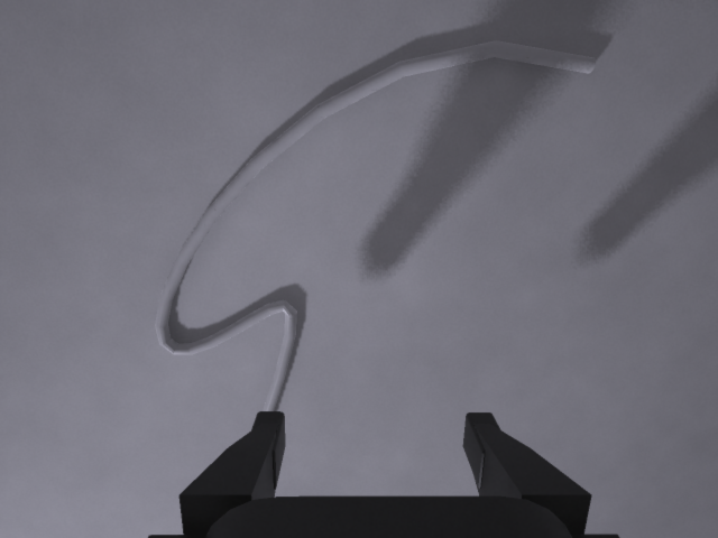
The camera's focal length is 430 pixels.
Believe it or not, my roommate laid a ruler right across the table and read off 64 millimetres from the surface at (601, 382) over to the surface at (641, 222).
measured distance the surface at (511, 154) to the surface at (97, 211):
125 millimetres
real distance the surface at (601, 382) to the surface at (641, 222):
64 millimetres
